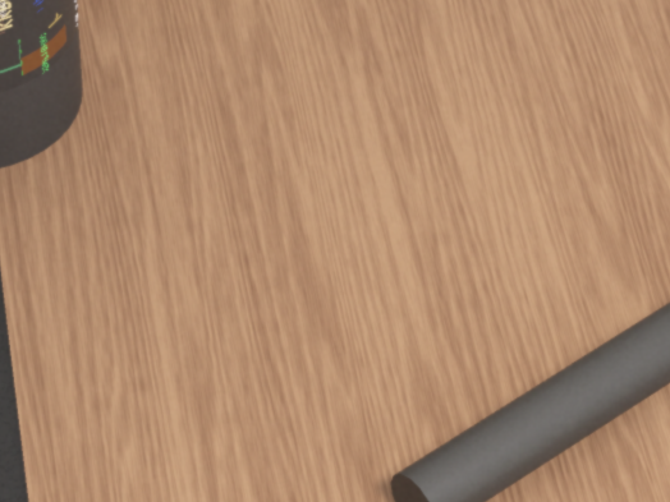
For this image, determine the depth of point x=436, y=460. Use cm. 105
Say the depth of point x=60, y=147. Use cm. 119
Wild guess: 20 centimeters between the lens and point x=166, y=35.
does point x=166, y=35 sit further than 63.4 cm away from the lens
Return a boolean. true
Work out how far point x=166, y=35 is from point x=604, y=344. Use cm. 25
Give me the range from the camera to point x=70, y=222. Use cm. 116.2
